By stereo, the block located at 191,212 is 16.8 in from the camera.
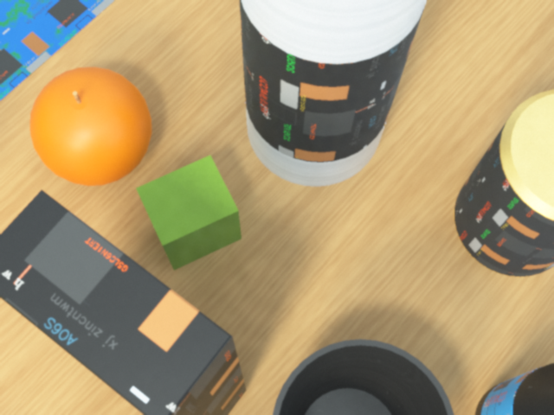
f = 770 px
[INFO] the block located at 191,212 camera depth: 16.8 in
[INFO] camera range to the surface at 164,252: 18.7 in
